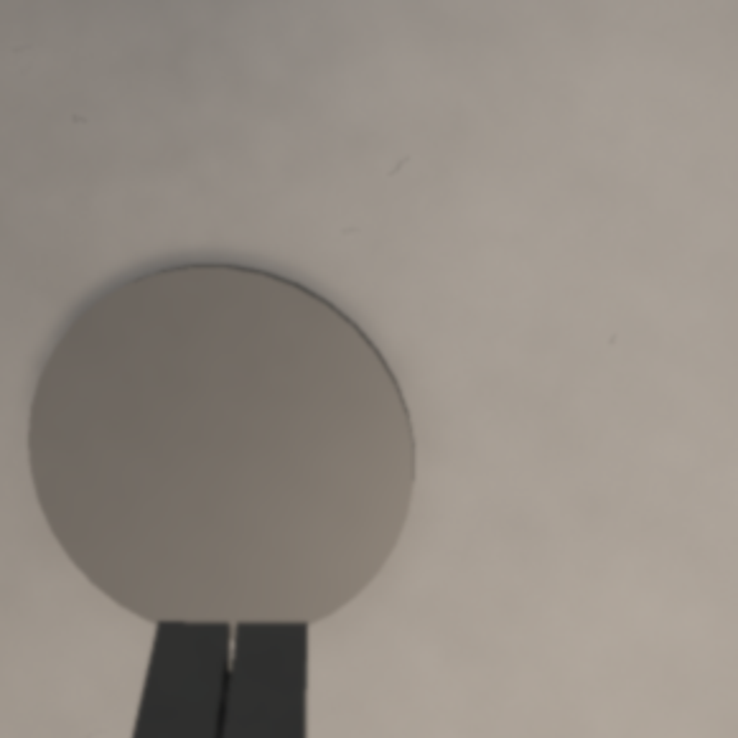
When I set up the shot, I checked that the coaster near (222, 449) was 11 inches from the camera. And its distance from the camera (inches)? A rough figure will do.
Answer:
11 inches
